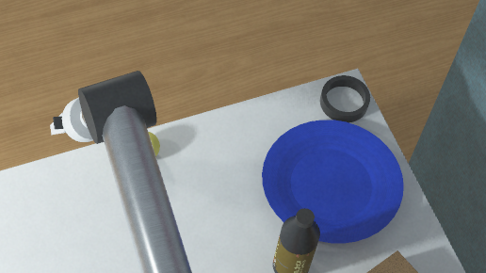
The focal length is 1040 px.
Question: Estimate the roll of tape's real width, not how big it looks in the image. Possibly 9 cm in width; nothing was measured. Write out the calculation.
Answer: Distance from the camera ~ 201.0 cm
Opposite edges: (320, 98), (369, 98)
Apparent span = 369 - 320 = 49 px
Real span = distance from the camera * apparent span / focal length = 201.0 * 49 / 1040 = 9.5 cm
